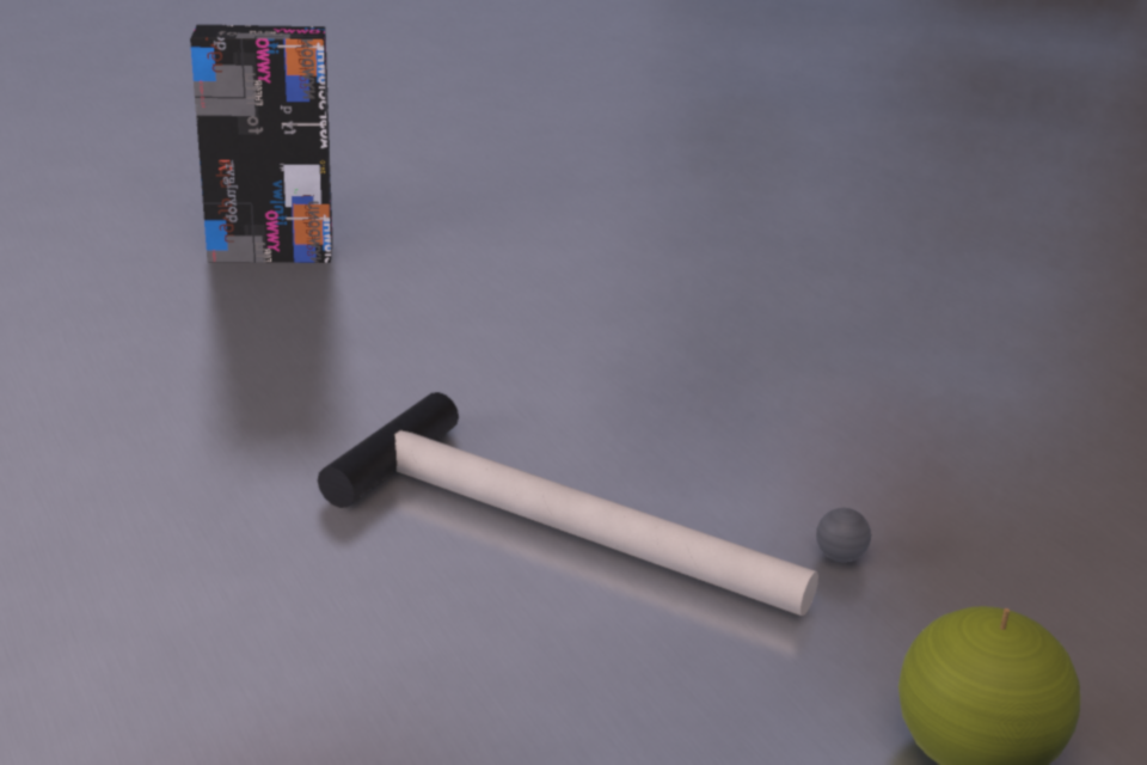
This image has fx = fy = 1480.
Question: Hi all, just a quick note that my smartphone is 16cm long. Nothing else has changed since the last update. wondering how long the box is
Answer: 18.3cm

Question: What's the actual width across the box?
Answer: 9.8cm

